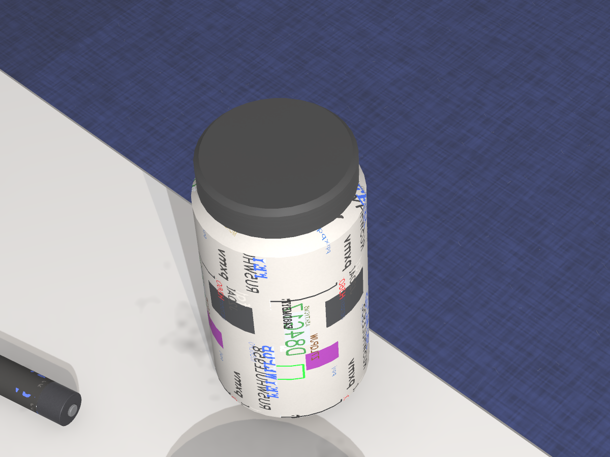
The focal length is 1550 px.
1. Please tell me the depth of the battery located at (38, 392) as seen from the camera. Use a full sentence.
Relative to the camera, the battery located at (38, 392) sits at a depth of 60.5 centimetres.
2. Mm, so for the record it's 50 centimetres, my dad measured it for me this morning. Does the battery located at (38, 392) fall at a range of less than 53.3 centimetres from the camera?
yep
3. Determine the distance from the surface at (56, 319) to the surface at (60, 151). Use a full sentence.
Taking depth into account, the surface at (56, 319) and the surface at (60, 151) are 8.1 centimetres apart.
